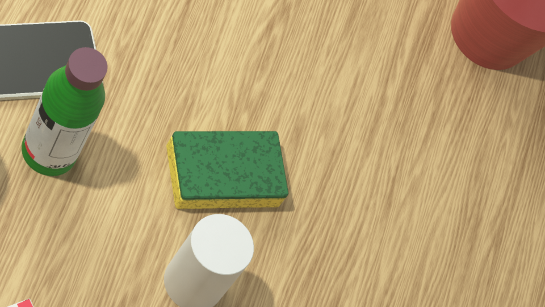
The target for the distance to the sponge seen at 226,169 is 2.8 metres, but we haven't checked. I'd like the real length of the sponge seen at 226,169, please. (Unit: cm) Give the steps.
Distance ≈ 137.6 cm
Opposite edges: (170, 170), (284, 169)
Apparent span = √((284 − 170)² + (170 − 169)²) = 114 px
Focal length ≈ 1640 px
Real span = distance × apparent span ÷ focal length = 137.6 × 114 ÷ 1640 = 9.6 cm
